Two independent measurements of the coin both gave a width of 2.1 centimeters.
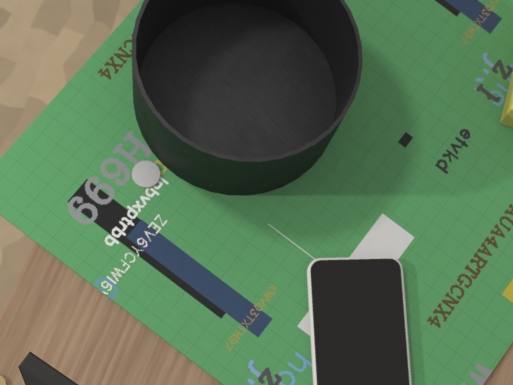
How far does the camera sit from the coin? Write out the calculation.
Physical span = 2.1 cm (given)
Endpoints: (132, 174), (160, 174)
Span in pixels = 160 - 132 = 28 px
Focal length ~ 1370 px
Depth = focal length * physical span / span in pixels = 1370 * 2.1 / 28 = 102.8 cm
